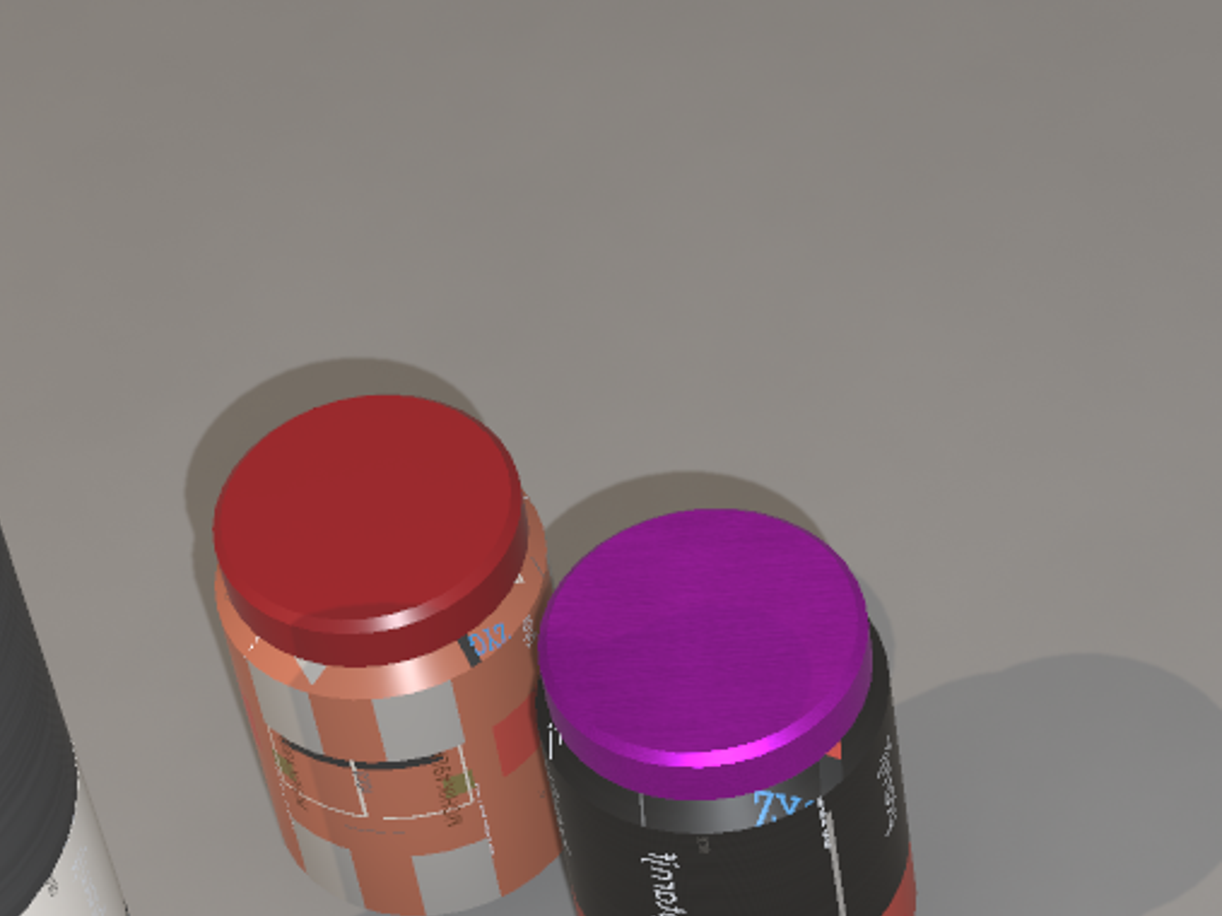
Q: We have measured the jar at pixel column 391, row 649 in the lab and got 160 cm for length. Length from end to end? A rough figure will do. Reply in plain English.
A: Roughly 12 cm. The 160 cm figure must have the wrong number or unit.
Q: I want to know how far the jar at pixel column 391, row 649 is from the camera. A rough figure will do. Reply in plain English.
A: About 102 cm from the camera.
